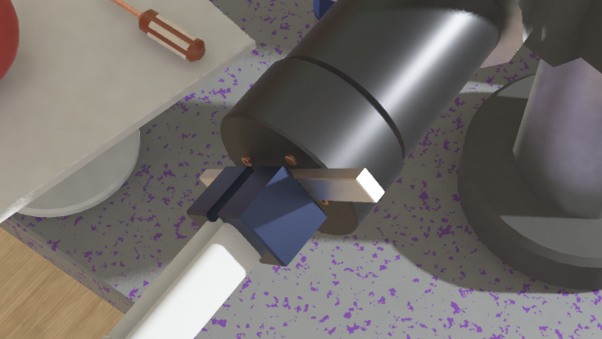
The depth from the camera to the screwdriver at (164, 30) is 0.586 m.
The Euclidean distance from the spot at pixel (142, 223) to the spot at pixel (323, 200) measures 0.265 m.
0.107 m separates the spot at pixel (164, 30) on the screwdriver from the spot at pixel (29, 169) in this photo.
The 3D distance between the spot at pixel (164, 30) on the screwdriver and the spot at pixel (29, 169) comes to 0.107 m.
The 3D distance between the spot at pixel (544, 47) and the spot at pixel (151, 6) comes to 0.252 m.
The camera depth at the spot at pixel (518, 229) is 0.592 m.
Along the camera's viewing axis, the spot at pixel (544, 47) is 0.457 m out.
